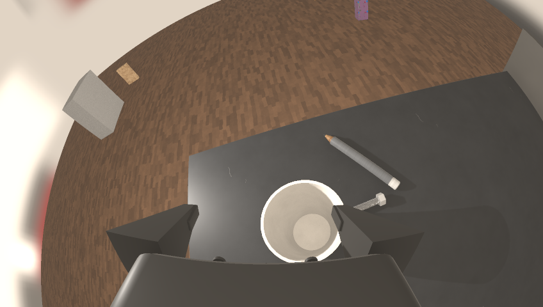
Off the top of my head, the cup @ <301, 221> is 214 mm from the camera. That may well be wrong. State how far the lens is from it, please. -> ~277 mm
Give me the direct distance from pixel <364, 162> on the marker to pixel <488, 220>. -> ~241 mm
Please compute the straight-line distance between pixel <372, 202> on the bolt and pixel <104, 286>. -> ~2214 mm
